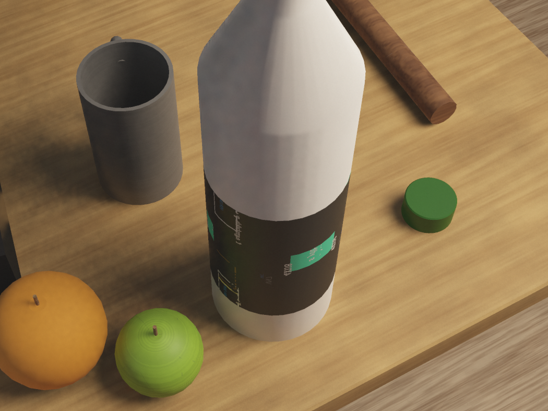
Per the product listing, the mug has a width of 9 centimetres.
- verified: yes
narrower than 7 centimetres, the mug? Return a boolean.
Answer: False
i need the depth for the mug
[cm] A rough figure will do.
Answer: 87 centimetres.
